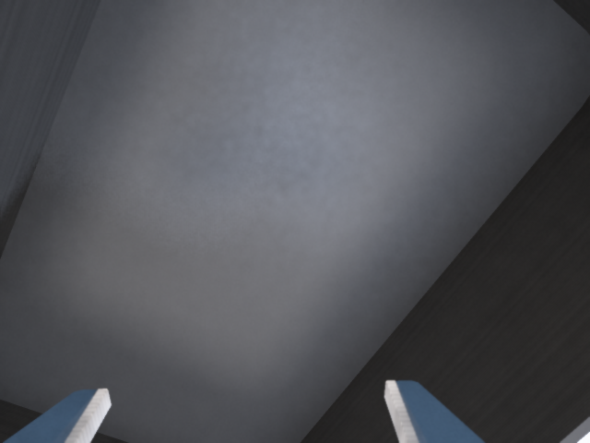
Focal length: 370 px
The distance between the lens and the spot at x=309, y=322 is 187 mm.
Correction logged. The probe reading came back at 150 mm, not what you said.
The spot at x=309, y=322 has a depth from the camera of 150 mm.
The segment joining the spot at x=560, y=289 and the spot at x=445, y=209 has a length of 45 mm.
